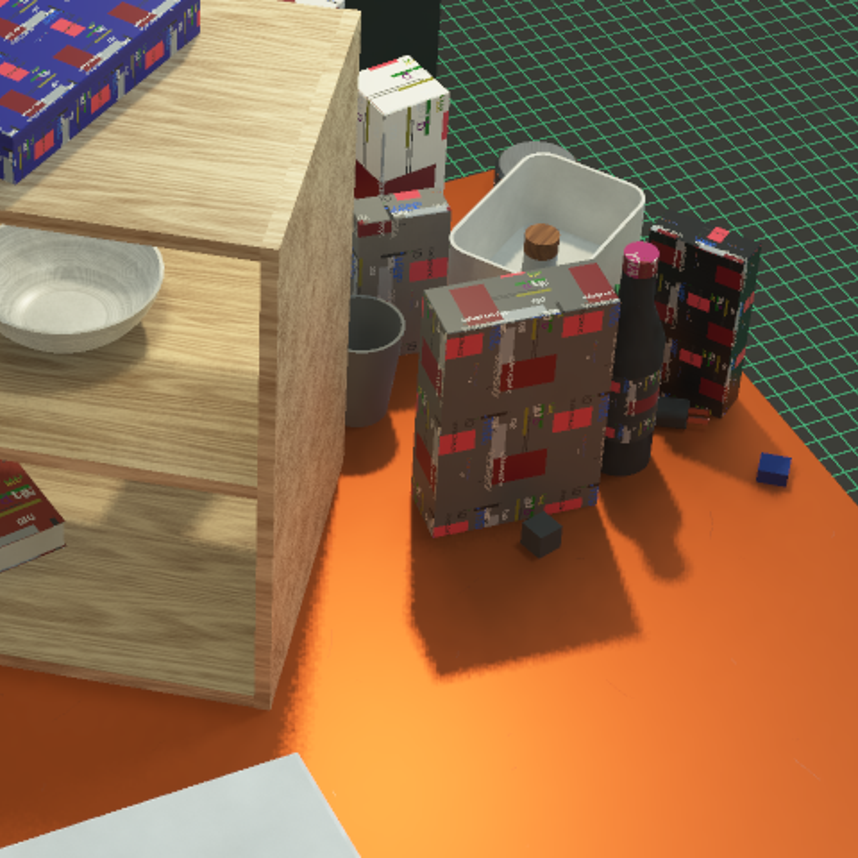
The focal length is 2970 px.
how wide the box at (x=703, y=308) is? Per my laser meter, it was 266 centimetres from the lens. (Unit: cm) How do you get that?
Distance ≈ 266.0 cm (from the question)
Edge pixels: (657, 307), (747, 322)
Size in the image = √((747 − 657)² + (322 − 307)²) = 91 px
True size = distance × size in the image / focal length = 266.0 × 91 / 2970 = 8.2 cm
